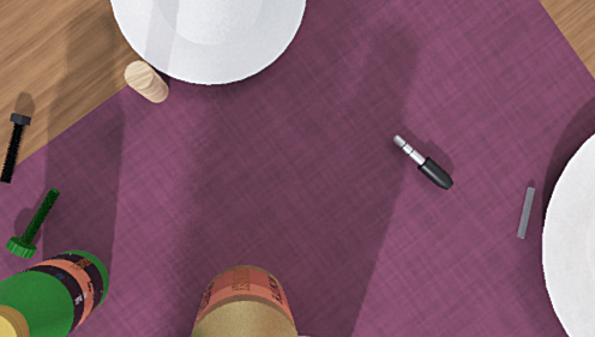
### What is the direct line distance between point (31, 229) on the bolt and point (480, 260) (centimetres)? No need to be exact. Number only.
34

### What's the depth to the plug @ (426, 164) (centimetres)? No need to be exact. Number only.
37

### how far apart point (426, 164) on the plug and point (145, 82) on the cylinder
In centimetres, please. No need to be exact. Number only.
21

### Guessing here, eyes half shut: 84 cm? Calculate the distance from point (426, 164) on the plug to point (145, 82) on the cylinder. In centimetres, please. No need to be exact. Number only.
21

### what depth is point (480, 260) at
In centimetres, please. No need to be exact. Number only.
39

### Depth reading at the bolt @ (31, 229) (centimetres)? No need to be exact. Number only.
34

